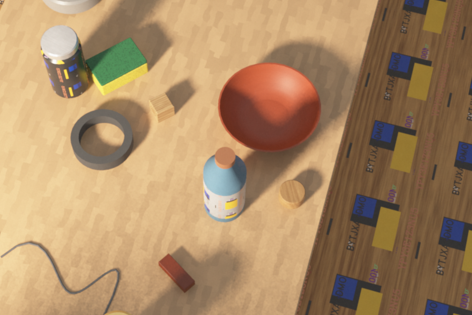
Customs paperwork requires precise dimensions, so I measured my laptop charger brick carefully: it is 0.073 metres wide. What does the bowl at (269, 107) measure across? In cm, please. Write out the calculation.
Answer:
Depth: about 156.1 cm
Opposite edges: (218, 107), (320, 107)
Size in pixels = 320 - 218 = 102 px
Focal length: about 940 px
Actual size = depth * size in pixels / focal length = 156.1 * 102 / 940 = 16.9 cm
